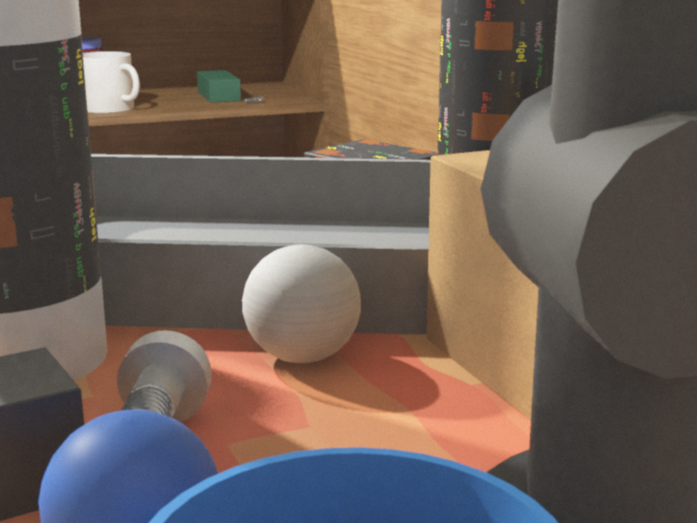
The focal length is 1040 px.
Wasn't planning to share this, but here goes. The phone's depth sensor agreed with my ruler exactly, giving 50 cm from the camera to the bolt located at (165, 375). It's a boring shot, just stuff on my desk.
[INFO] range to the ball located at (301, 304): 55.6 cm
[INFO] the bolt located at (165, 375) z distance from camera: 50 cm
